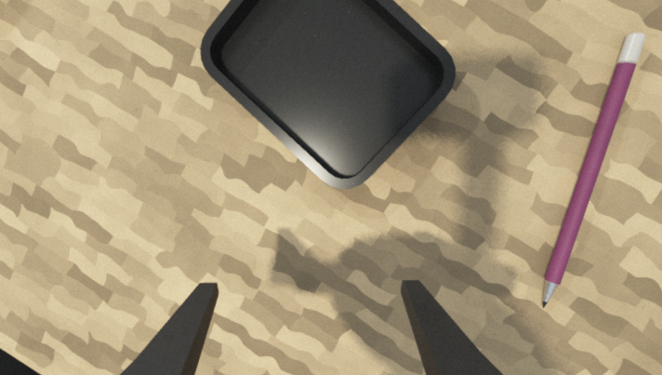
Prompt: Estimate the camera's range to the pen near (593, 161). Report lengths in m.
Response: 0.163 meters

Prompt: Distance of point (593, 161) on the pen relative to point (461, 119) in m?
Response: 0.065 meters

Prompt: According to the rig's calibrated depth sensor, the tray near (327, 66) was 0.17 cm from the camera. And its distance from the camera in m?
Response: I think there's been a mix-up: it looks like 0.17 meters, not 0.17 cm.

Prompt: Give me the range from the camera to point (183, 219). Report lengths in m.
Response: 0.188 meters

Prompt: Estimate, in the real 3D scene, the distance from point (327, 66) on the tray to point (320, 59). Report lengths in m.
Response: 0.006 meters

